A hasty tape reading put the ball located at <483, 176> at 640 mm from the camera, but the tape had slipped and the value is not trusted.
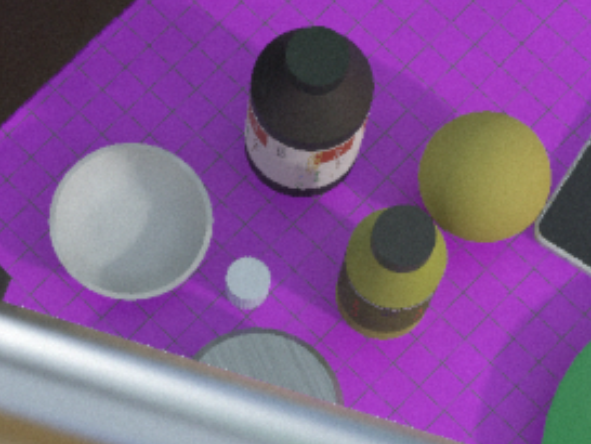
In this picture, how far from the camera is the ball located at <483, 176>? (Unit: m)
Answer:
Around 1.077 m
